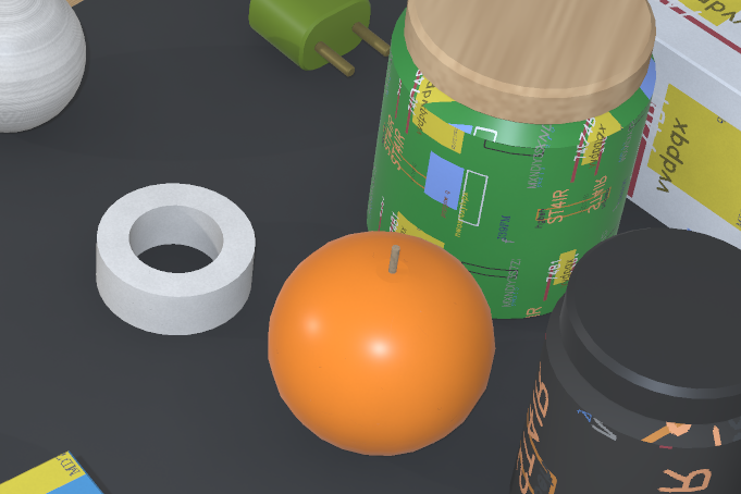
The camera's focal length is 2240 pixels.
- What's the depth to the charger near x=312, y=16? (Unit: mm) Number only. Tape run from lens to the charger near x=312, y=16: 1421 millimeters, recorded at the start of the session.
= 1421
